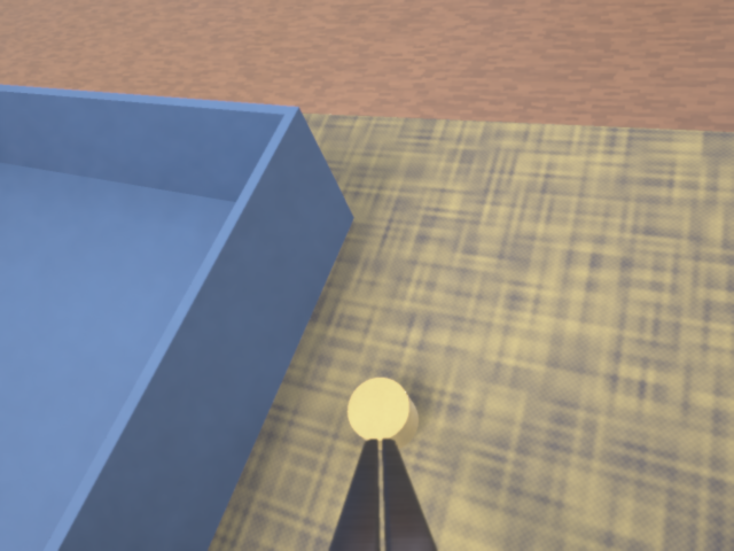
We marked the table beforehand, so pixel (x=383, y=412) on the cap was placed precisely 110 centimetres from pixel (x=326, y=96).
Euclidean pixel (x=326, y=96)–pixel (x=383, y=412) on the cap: 110 centimetres
